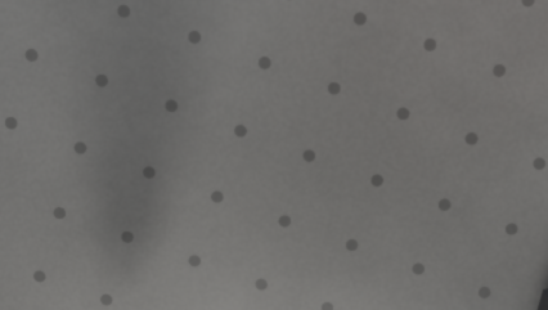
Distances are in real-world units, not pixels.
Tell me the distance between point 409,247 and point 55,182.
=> 6.6 centimetres
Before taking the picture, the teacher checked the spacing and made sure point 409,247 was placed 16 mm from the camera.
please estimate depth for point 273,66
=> 15.4 centimetres
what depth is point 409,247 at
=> About 16 centimetres, going by the photo. Is 16 mm a typo?
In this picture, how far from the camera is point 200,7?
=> 15.3 centimetres
